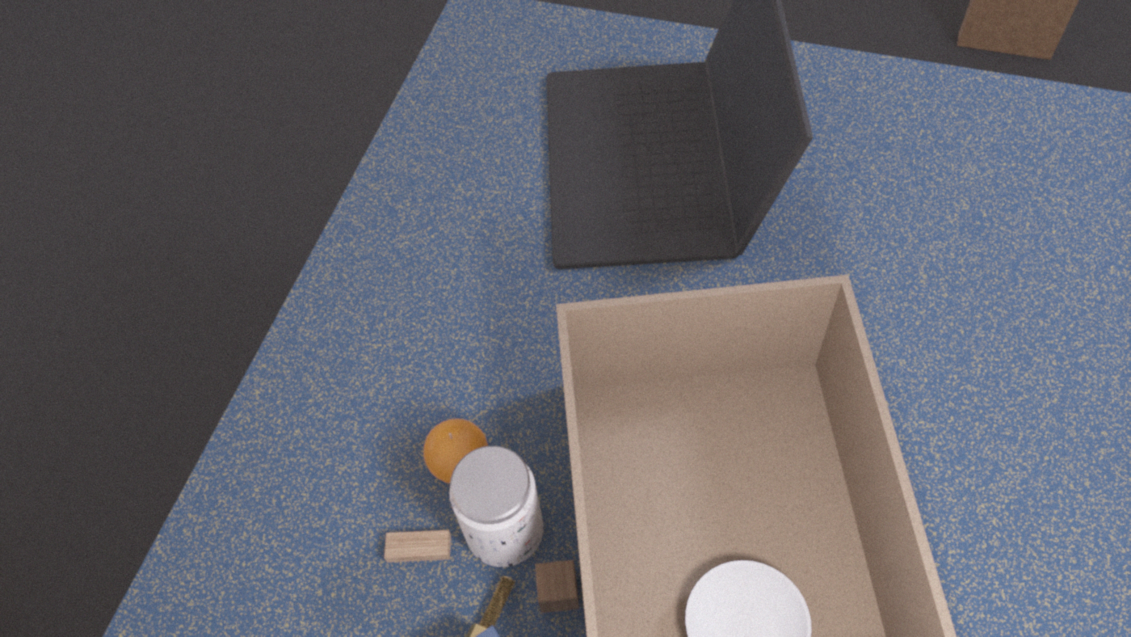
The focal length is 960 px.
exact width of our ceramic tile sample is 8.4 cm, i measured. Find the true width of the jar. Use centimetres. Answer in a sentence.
Measured across, the jar comes to 8 cm.
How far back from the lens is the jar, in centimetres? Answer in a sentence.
Relative to the camera, the jar sits at a depth of 90.7 cm.
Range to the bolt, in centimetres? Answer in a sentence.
Along the camera's viewing axis, the bolt is 97 cm out.
